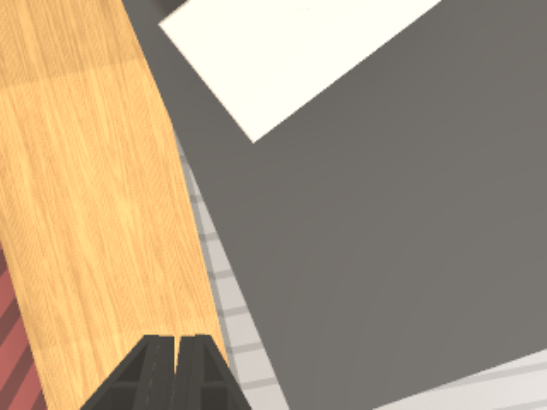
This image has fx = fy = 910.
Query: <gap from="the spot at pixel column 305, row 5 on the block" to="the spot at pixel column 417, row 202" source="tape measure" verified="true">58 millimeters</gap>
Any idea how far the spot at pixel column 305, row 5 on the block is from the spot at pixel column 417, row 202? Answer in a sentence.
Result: From the spot at pixel column 305, row 5 on the block to the spot at pixel column 417, row 202 it is 58 millimeters.
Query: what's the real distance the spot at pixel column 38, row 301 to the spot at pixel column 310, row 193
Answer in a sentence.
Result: In the real scene, the spot at pixel column 38, row 301 and the spot at pixel column 310, row 193 are separated by 770 millimeters, point to point.
